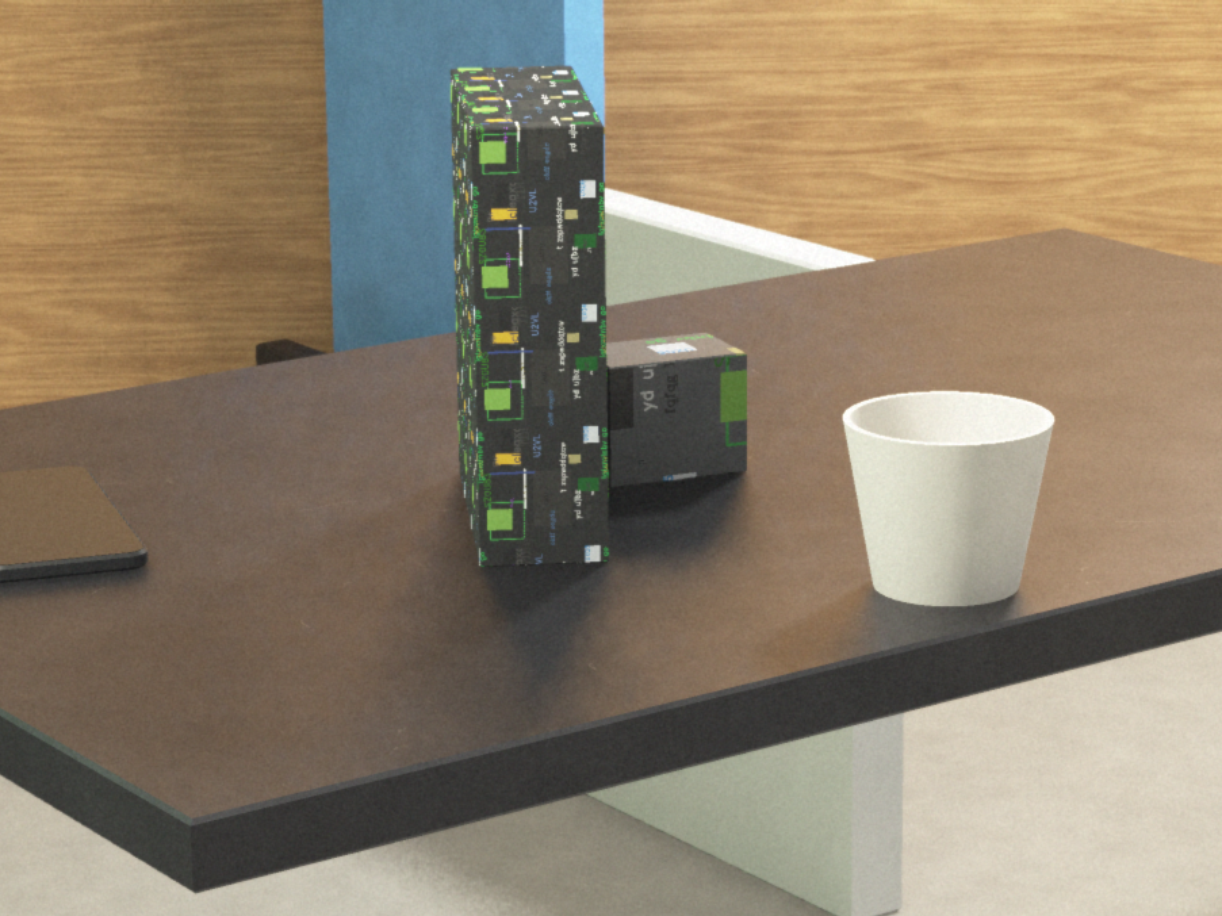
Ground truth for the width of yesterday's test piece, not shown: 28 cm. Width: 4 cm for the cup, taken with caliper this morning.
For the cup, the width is 4 cm.
